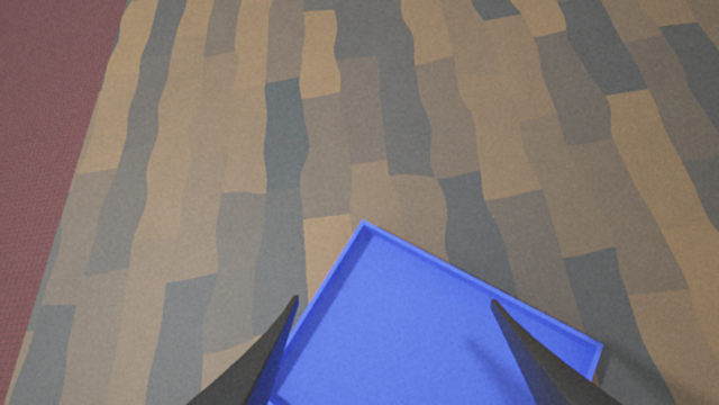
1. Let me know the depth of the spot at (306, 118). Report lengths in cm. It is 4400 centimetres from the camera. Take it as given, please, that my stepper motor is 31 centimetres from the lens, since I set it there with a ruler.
That 4400 centimetres doesn't fit this picture. I'd estimate 37 centimetres.
